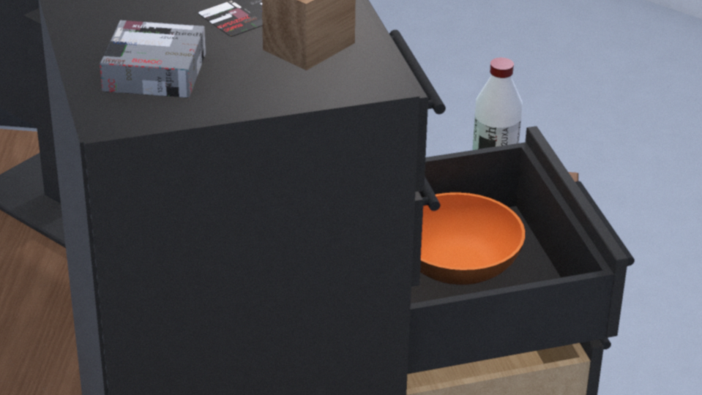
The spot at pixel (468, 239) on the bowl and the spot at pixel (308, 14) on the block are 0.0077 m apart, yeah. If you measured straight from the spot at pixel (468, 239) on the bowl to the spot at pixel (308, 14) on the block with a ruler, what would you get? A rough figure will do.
About 0.4 m, going by the photo. Is 0.0077 m a typo?
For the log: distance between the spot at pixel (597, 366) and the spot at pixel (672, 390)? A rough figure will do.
approximately 1.6 m
